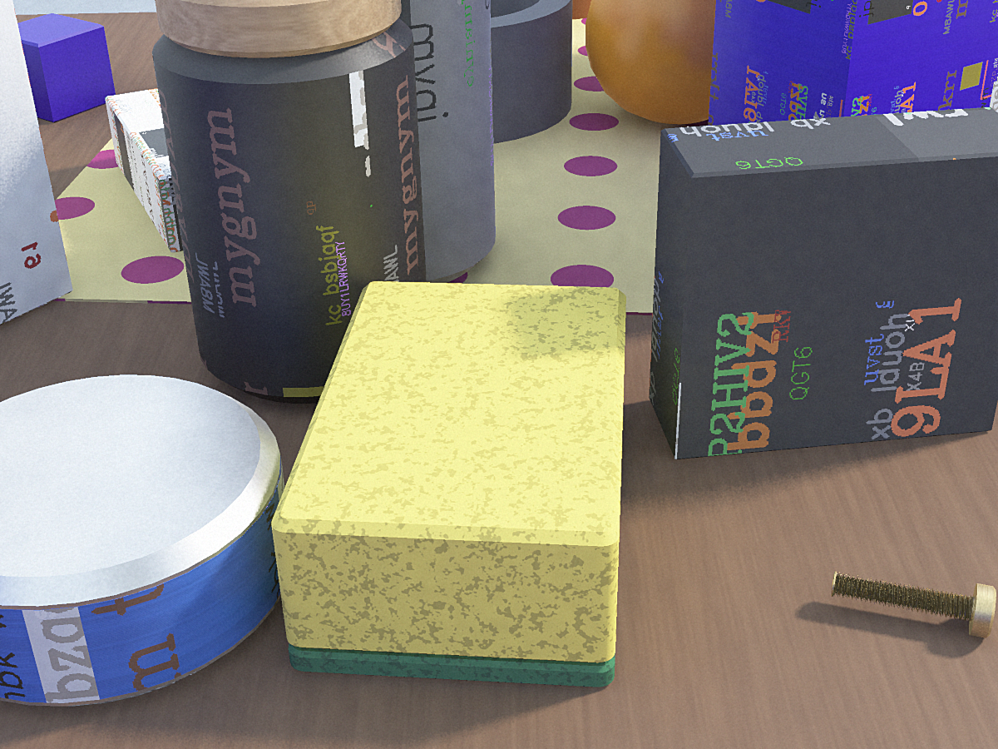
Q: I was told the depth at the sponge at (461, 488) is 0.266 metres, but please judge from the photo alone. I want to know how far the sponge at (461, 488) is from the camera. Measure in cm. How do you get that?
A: Real span ≈ 6.9 cm
Opposite edges: (288, 477), (620, 487)
Span in the image = sqrt((620 - 288)^2 + (487 - 477)^2) = 332 px
Focal length ≈ 1340 px
Distance = focal length * real span / span in the image = 1340 * 6.9 / 332 = 27.8 cm
